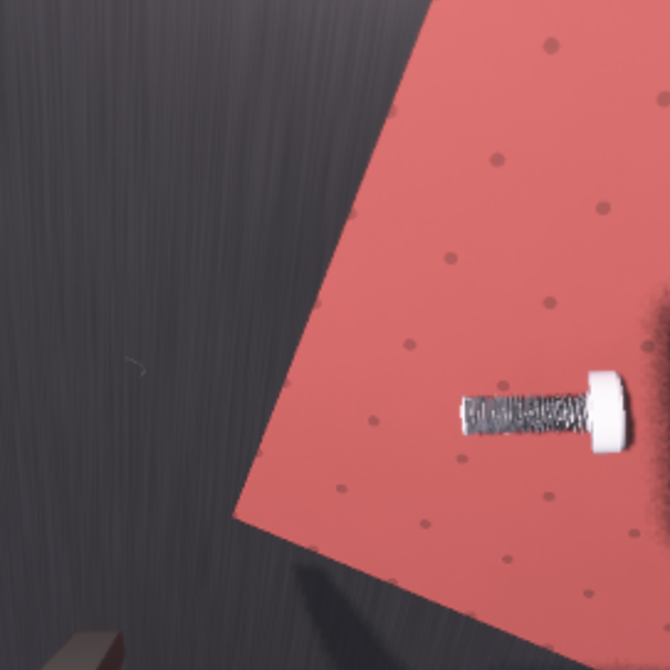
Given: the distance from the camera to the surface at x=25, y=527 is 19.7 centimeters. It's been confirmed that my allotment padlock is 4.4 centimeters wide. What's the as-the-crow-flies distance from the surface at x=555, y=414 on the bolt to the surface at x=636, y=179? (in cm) 4.5
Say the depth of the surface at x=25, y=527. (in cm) 19.7
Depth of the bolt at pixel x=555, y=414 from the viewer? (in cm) 13.3
